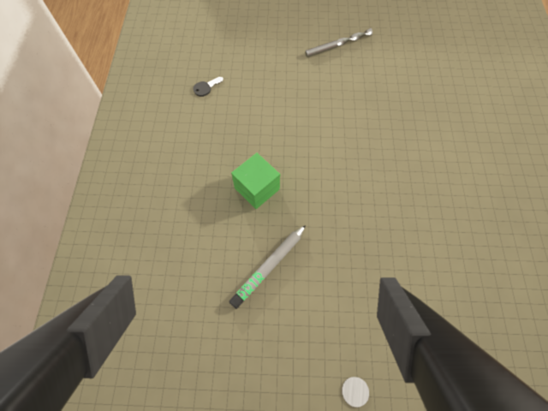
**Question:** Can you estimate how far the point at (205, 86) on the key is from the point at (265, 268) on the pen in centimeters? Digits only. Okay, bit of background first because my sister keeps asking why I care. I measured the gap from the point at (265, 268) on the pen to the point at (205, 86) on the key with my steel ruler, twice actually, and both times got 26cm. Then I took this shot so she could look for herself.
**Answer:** 26

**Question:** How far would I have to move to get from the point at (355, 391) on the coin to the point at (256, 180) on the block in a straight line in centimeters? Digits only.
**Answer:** 22.6

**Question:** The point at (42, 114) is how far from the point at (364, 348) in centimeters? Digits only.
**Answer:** 90

